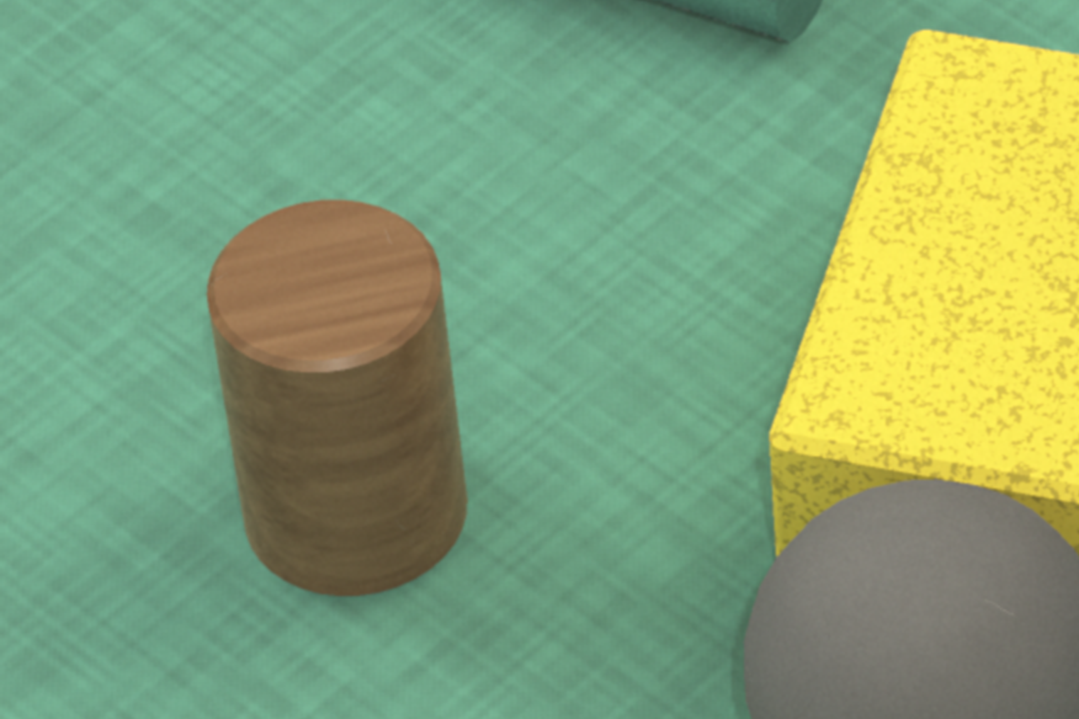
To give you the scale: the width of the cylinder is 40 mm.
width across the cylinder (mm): 40
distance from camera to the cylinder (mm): 967
